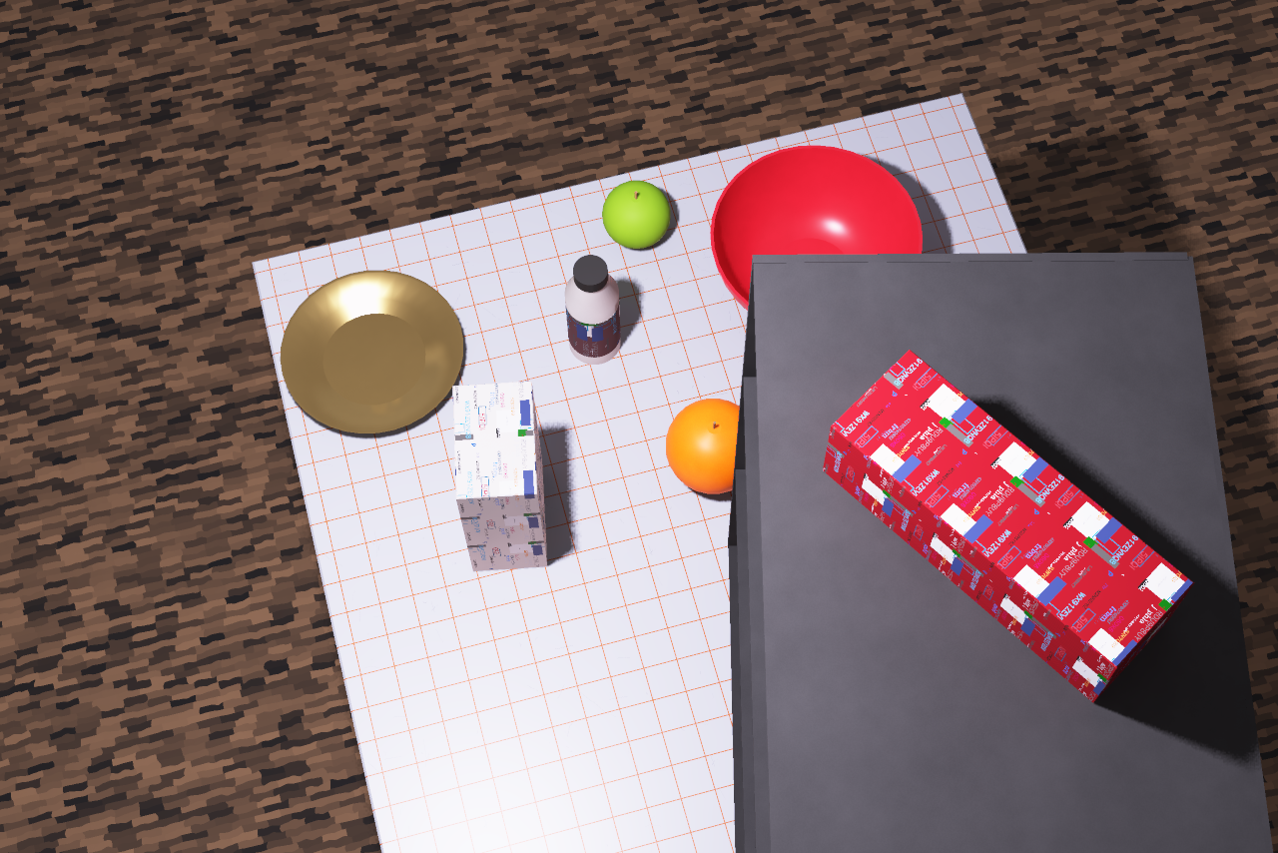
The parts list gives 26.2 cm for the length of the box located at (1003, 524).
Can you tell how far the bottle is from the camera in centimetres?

212 cm.

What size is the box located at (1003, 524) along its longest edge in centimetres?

26.2 cm.

